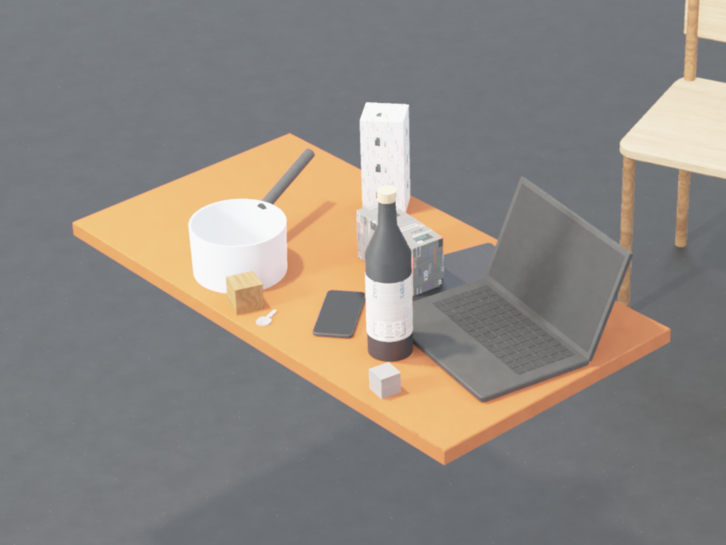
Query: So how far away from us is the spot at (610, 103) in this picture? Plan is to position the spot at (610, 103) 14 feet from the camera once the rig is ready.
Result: About 20.7 feet
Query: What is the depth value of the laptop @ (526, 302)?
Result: About 12.4 feet
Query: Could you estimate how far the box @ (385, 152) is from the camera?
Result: About 13.2 feet
